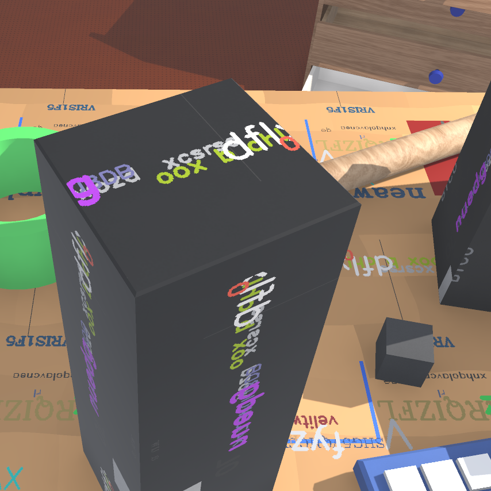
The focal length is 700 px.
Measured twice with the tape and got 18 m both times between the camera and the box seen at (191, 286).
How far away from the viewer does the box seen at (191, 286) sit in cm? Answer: Roughly 17.8 cm. The 18 m figure must have the wrong number or unit.
